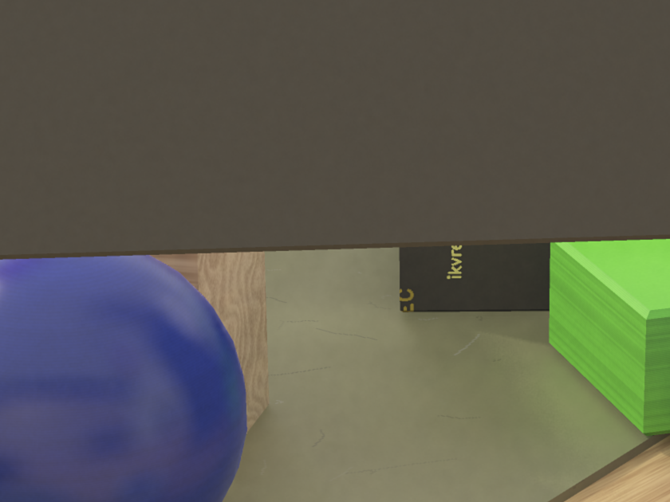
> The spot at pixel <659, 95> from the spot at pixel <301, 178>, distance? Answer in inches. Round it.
2 inches
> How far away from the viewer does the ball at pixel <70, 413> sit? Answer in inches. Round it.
15 inches
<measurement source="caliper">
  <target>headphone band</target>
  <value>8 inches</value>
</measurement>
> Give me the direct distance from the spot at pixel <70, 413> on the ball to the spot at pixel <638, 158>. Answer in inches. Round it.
5 inches
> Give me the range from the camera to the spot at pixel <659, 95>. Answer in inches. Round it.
11 inches
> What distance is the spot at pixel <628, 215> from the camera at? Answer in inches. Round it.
11 inches
